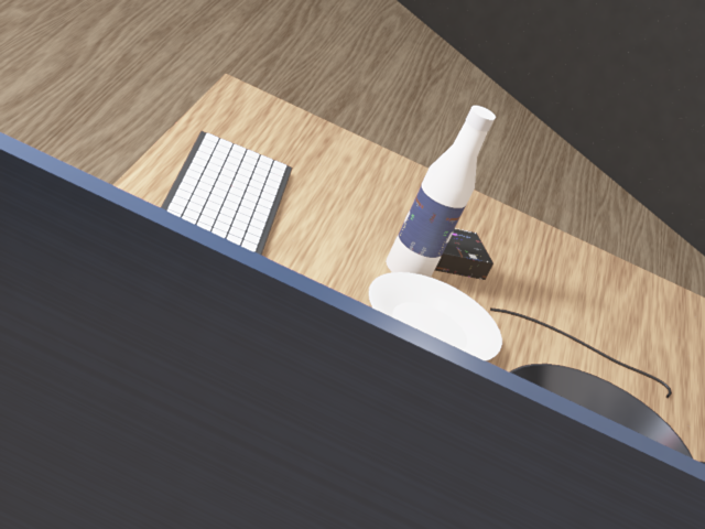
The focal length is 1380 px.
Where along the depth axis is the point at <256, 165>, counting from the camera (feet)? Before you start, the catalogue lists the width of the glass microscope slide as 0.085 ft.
Maybe 5.8 ft.

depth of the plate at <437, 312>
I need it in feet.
Somewhere near 5.5 ft.

